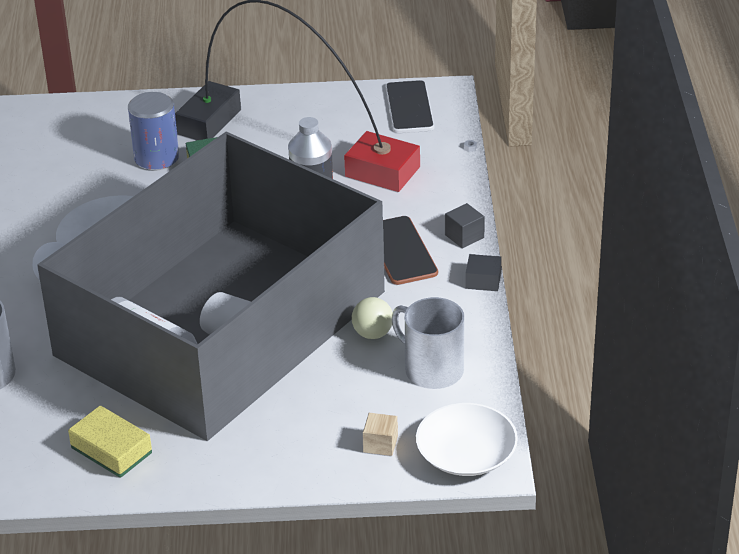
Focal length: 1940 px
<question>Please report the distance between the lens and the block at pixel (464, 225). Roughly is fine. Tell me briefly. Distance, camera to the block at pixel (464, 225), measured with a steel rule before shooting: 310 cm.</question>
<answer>It's 310 cm away.</answer>
